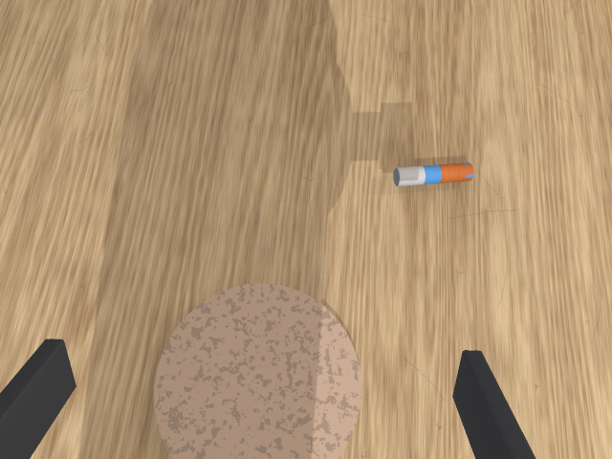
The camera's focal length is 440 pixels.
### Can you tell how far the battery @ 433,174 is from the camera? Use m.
0.245 meters.

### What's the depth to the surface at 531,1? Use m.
0.305 meters.

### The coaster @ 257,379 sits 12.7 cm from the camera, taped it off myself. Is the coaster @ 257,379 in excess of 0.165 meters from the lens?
No.

